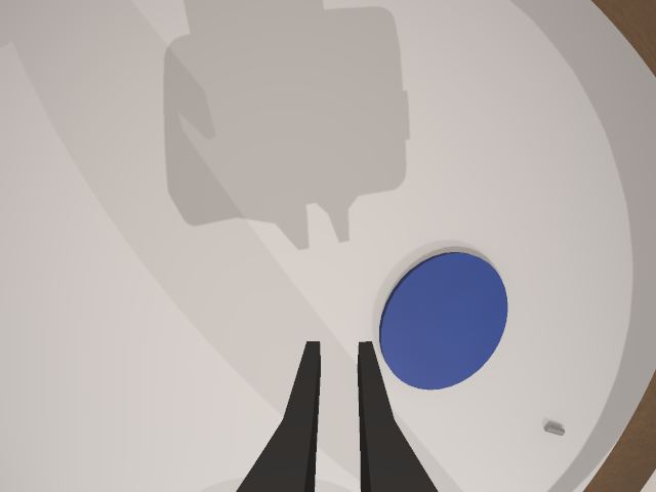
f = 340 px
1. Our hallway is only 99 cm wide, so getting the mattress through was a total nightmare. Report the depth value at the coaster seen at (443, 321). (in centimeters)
18.2 cm
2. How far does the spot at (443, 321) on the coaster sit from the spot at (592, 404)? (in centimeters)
23.1 cm
